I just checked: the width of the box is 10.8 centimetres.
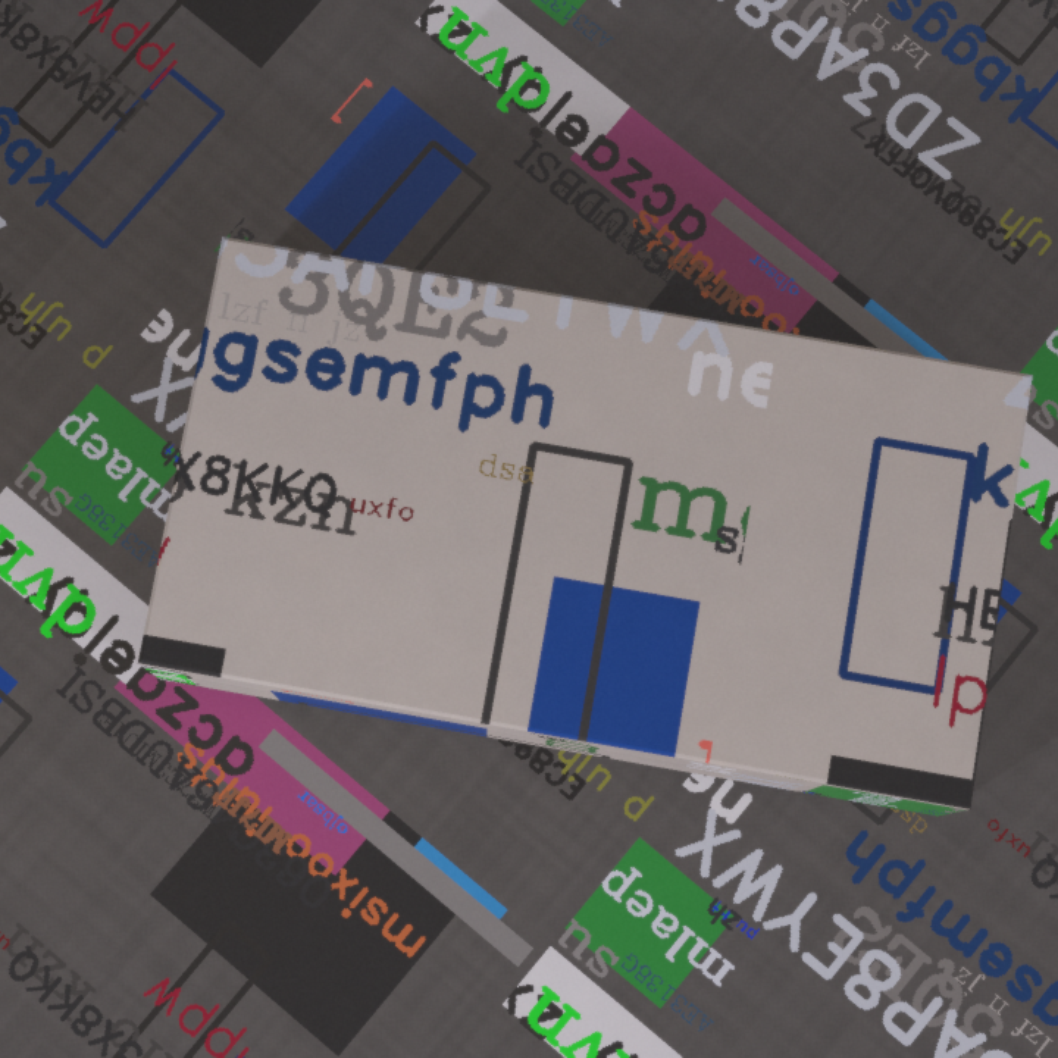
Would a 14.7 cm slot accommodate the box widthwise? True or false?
True.

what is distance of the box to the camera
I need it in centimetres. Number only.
57.8

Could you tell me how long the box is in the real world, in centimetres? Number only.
19.9

